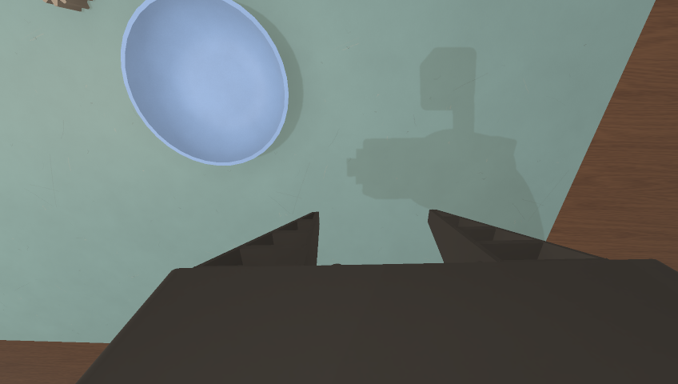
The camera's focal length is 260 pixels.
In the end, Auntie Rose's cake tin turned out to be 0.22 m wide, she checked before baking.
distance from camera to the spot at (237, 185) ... 0.267 m
